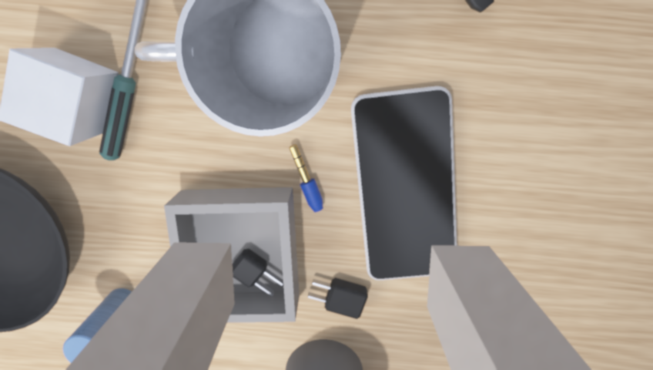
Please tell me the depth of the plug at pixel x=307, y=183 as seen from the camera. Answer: 337 millimeters.
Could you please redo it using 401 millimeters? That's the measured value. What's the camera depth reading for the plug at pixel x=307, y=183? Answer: 401 millimeters.
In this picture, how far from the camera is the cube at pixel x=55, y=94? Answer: 339 millimeters.
